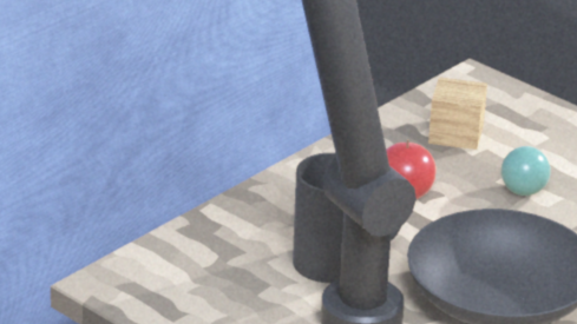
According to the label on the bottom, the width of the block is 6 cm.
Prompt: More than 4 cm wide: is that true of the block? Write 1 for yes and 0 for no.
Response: 1

